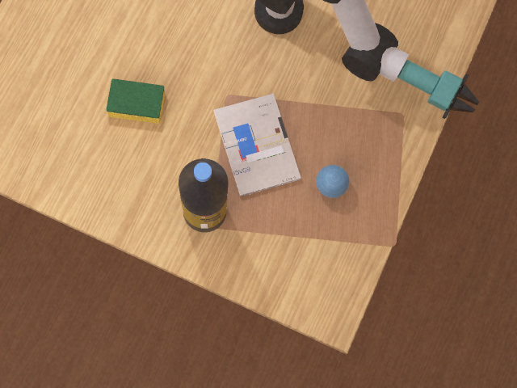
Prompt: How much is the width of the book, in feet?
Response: 0.4 ft

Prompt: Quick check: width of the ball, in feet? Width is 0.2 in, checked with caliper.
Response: I think there's been a mix-up: it looks like 0.2 ft, not 0.2 in.

